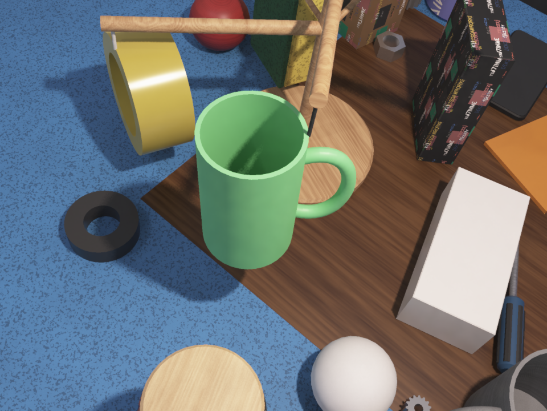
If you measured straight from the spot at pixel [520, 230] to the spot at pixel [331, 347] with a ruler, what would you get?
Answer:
Roughly 216 millimetres
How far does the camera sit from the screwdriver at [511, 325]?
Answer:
Roughly 517 millimetres
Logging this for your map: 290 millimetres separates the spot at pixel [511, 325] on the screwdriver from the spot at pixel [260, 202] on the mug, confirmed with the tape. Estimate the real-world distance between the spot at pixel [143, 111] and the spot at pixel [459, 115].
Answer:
Roughly 296 millimetres
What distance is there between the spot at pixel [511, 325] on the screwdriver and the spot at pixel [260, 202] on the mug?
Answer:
290 millimetres
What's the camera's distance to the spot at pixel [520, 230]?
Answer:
Roughly 531 millimetres
